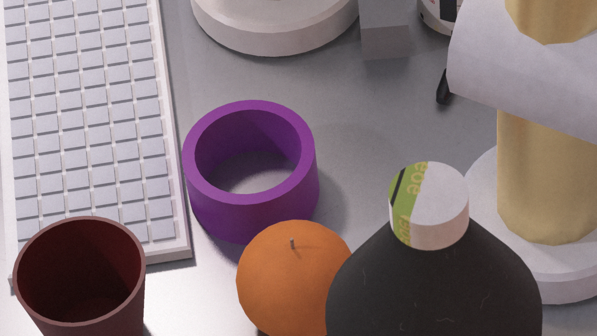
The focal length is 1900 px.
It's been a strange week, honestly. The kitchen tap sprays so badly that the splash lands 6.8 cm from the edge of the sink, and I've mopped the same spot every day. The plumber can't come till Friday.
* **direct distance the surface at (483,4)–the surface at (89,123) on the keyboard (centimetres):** 37.5
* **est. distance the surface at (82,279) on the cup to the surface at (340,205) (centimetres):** 19.3
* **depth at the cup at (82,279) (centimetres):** 130.9
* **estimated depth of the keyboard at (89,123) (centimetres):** 140.5
